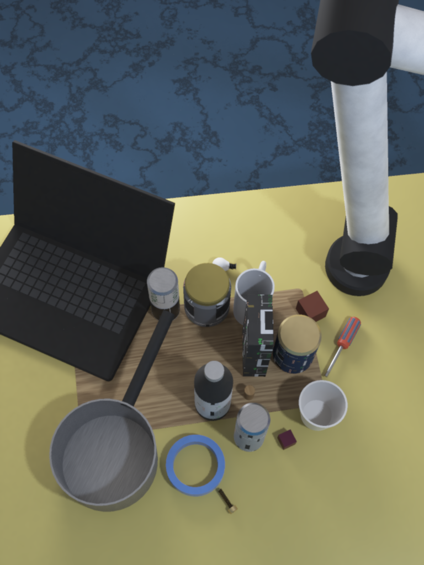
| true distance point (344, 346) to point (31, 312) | 574 millimetres. |
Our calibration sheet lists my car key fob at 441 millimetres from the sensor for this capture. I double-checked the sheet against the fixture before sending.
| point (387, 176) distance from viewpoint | 1124 millimetres. |
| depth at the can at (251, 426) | 1169 millimetres. |
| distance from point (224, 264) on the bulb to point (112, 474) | 431 millimetres. |
